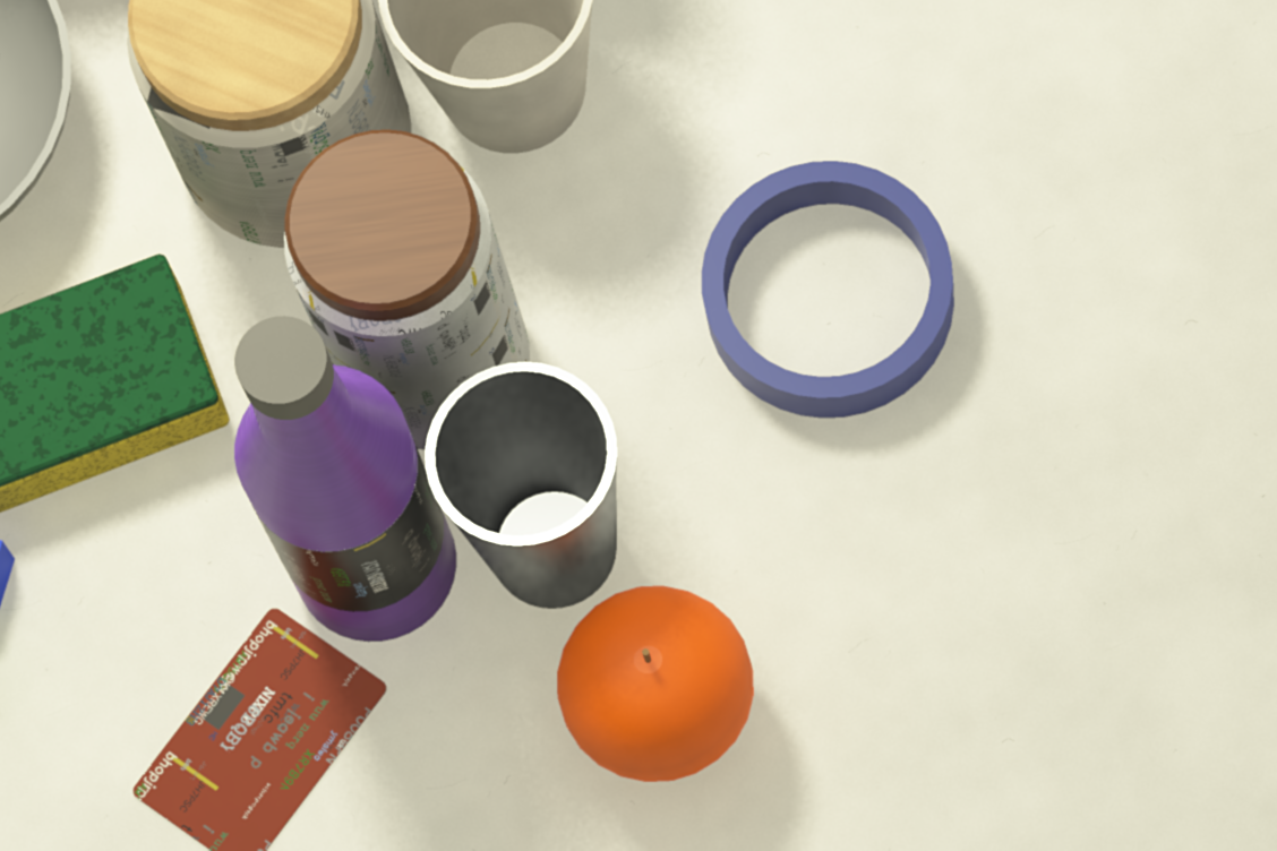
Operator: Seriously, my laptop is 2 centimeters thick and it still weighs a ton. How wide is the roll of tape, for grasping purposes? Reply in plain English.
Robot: Looks like 9 centimeters.
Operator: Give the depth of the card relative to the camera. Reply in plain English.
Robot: It's about 184 centimeters away.
